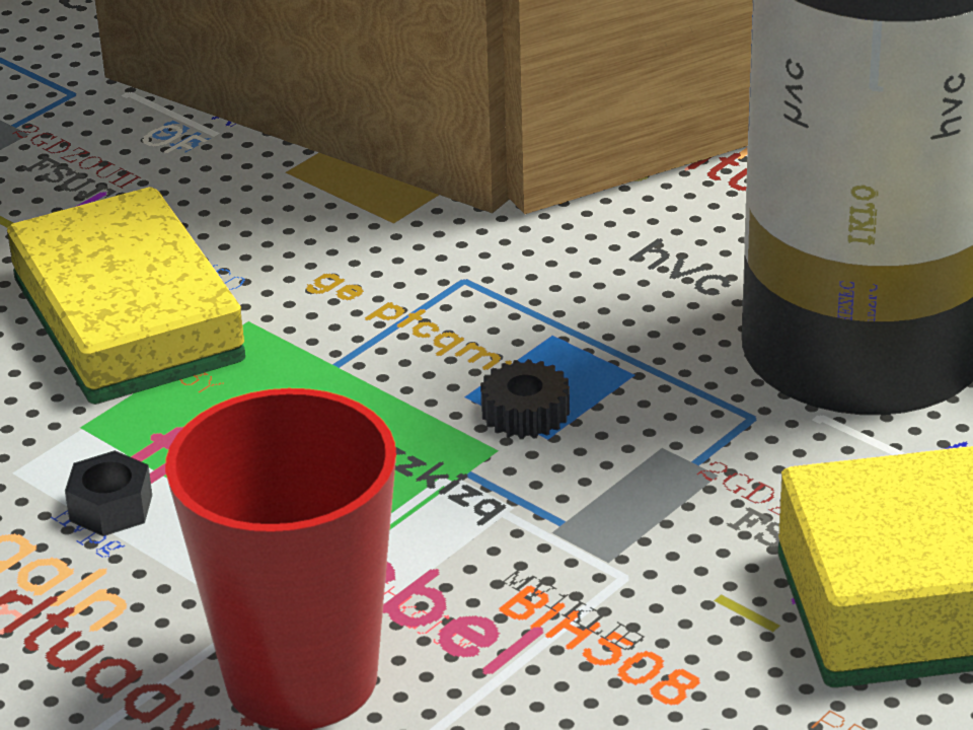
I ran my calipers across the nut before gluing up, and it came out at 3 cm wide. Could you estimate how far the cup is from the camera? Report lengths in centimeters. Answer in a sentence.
That's 80 cm.
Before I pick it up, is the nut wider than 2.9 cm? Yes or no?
Yes
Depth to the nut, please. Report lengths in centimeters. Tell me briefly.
92.7 cm.
